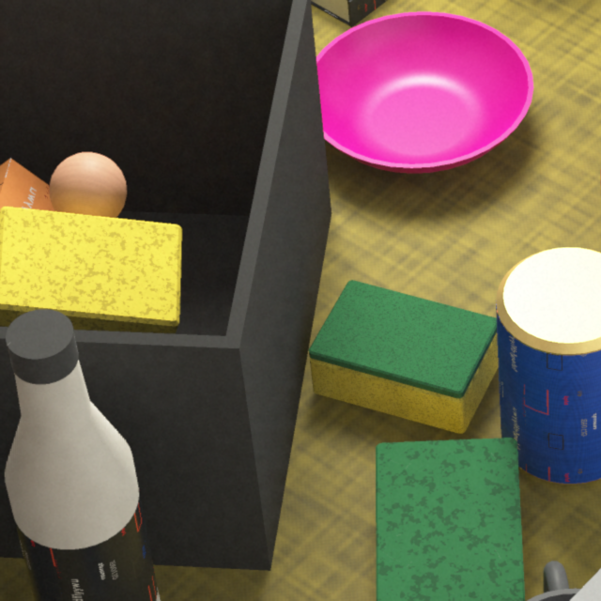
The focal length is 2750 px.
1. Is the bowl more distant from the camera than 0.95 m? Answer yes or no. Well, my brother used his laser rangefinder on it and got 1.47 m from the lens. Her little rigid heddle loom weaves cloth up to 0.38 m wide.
Yes.
